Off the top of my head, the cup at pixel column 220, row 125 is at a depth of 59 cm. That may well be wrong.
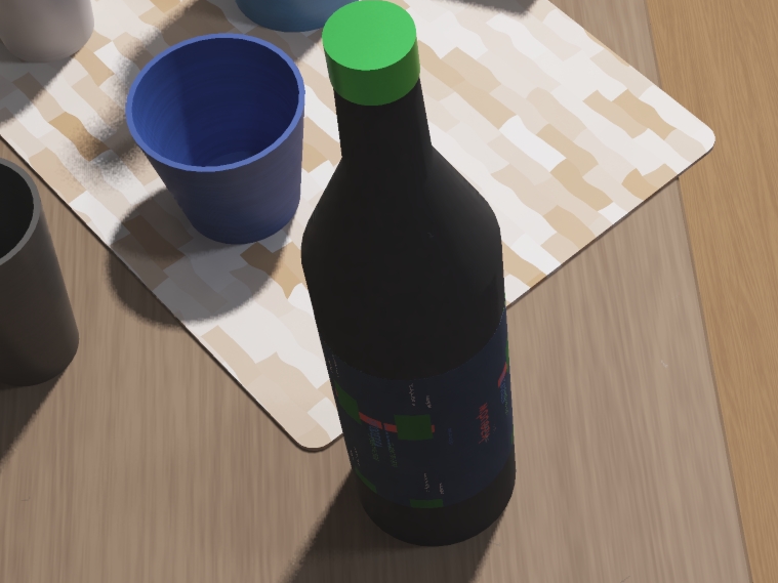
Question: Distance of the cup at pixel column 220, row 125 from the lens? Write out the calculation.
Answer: Physical span ≈ 8.3 cm
Endpoints: (162, 180), (304, 85)
Span in the image = √((304 − 162)² + (180 − 85)²) = 171 px
Focal length ≈ 1650 px
Distance = focal length × physical span / span in the image = 1650 × 8.3 / 171 = 80.1 cm
